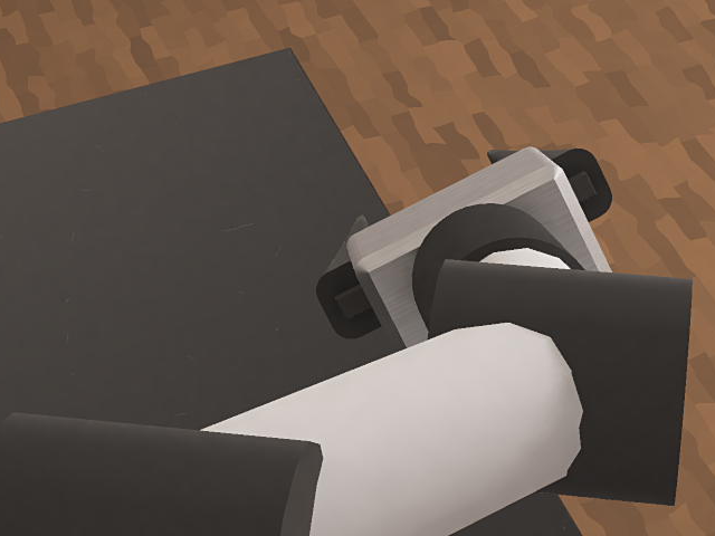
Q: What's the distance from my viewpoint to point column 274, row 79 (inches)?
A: ~56.8 in
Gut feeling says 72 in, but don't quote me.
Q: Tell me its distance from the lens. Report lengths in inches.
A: ~56.8 in
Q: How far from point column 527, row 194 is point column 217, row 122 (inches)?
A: ~31.9 in
